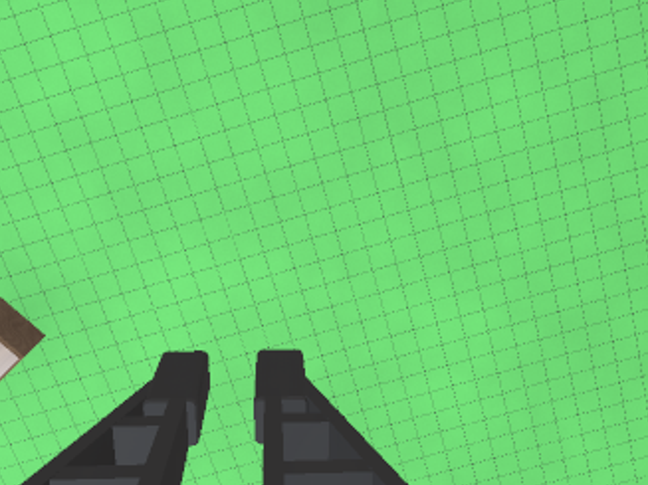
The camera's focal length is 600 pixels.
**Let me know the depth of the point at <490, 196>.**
24.3 cm

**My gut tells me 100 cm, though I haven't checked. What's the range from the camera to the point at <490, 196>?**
24.3 cm

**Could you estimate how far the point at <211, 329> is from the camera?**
24.8 cm

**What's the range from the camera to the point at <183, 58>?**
22.3 cm

